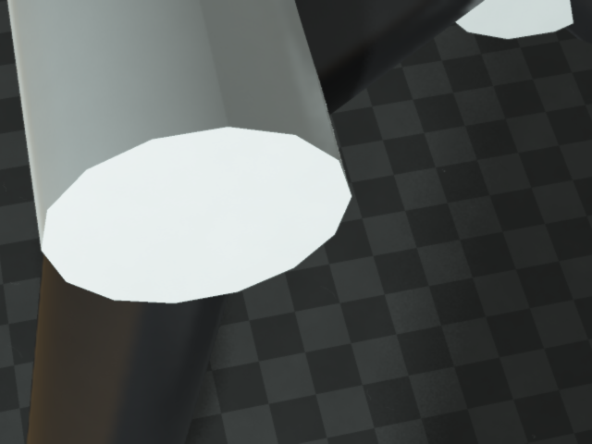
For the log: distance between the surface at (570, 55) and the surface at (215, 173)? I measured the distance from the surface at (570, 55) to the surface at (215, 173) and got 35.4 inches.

It's 35.4 inches.

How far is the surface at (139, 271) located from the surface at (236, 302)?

I get 26 inches.

